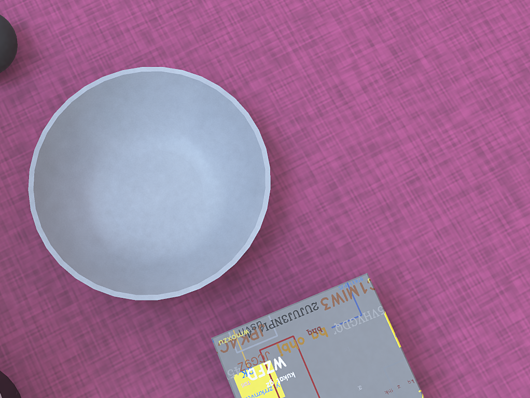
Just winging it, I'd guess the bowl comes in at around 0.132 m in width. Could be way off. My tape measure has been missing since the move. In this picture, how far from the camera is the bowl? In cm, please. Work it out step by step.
Actual size: about 14.1 cm
Edges: (28, 186), (269, 180)
Apparent size = sqrt((269 - 28)^2 + (186 - 180)^2) = 241 px
Focal length: about 780 px
Distance from the camera = focal length * actual size / apparent size = 780 * 14.1 / 241 = 45.6 cm
